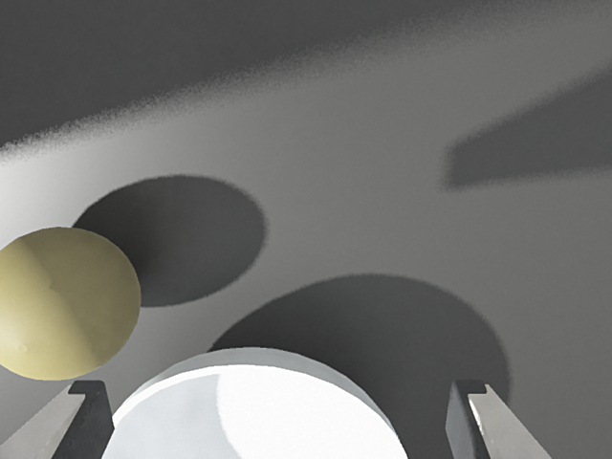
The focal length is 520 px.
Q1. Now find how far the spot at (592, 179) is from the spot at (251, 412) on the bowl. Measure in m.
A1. About 0.18 metres

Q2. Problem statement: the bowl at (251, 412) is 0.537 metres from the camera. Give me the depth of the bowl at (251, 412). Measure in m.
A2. 0.537 metres

